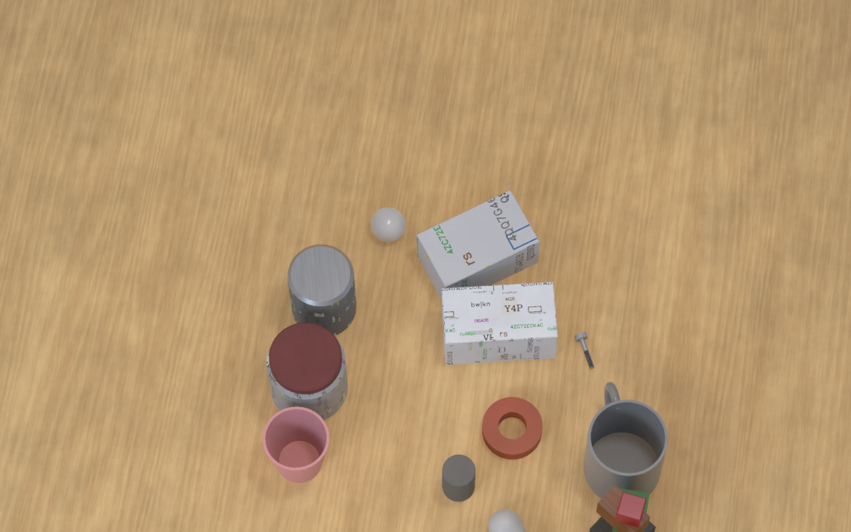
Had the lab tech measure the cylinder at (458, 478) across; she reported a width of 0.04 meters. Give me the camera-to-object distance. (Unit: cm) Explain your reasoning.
Actual span ≈ 4.0 cm (as stated)
Edges: (442, 478), (475, 478)
Span in pixels = 475 - 442 = 33 px
Focal length ≈ 2900 px
Depth = focal length * actual span / span in pixels = 2900 * 4.0 / 33 = 351.5 cm
